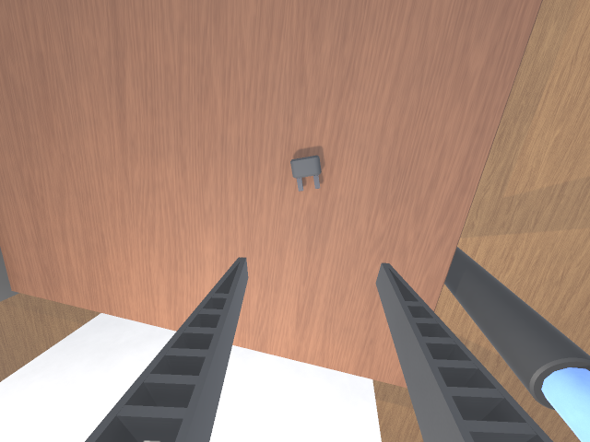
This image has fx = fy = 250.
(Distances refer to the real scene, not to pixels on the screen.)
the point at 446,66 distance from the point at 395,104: 60 millimeters
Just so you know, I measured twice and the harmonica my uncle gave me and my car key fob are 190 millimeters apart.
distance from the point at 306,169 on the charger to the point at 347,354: 296 millimeters
